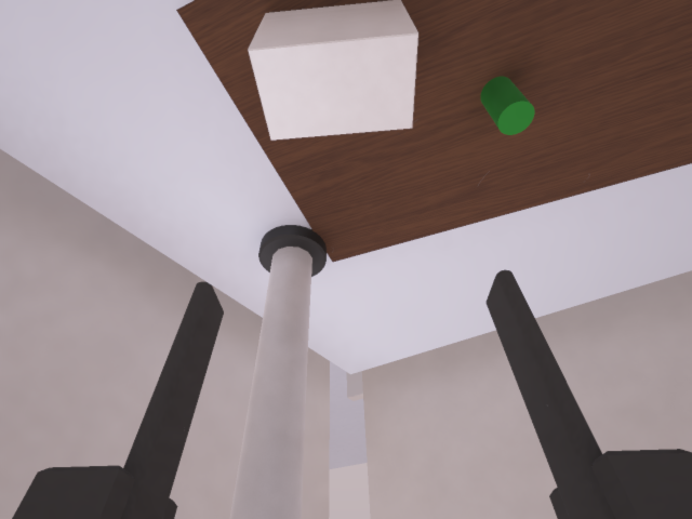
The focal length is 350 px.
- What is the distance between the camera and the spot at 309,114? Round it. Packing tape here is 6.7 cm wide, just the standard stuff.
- 25 cm.
